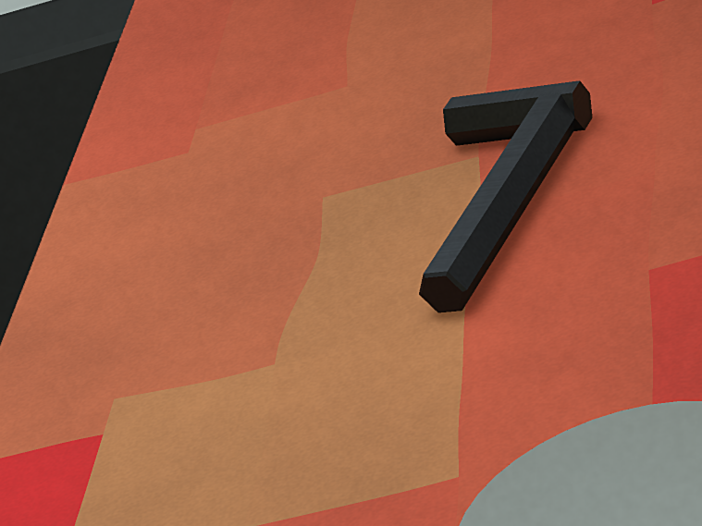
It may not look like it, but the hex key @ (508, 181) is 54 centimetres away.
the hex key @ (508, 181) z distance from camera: 54 centimetres
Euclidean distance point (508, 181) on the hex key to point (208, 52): 15 centimetres
